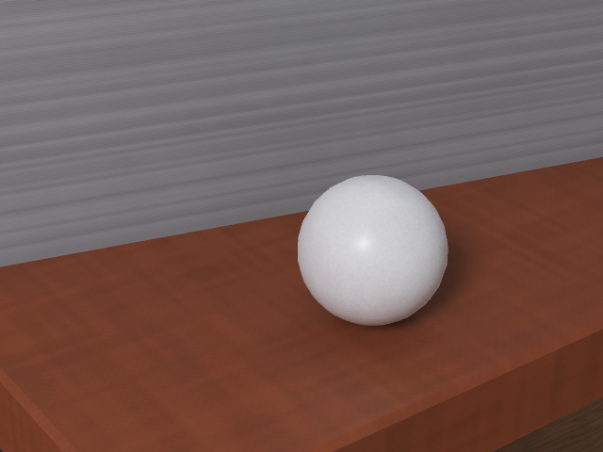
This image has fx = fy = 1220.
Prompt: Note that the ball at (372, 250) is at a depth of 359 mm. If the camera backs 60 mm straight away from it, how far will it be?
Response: 419 mm

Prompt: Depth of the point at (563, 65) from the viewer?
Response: 480 mm

